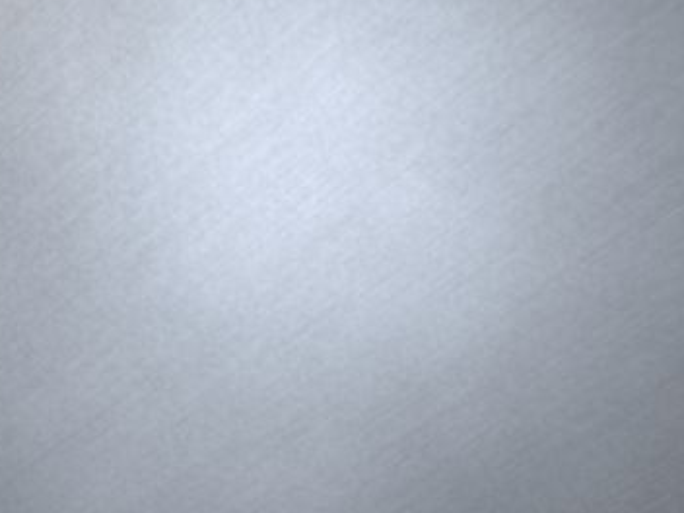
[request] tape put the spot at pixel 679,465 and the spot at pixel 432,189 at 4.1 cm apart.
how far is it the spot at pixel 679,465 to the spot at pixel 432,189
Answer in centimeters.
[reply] 4.1 cm
